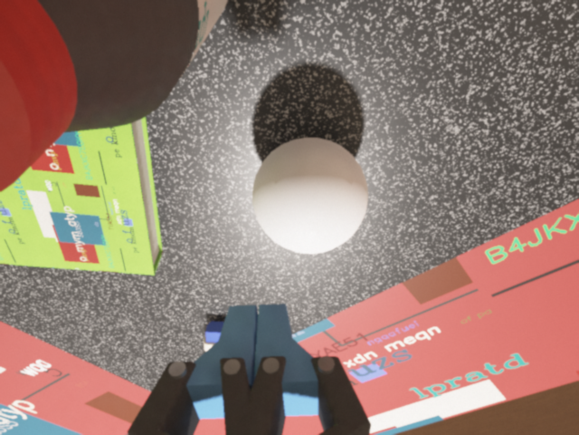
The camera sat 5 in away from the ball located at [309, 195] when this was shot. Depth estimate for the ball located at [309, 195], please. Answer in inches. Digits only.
5
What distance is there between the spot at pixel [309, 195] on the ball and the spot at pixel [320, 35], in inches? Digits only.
2.2
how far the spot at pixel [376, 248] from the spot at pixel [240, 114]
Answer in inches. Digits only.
3.9
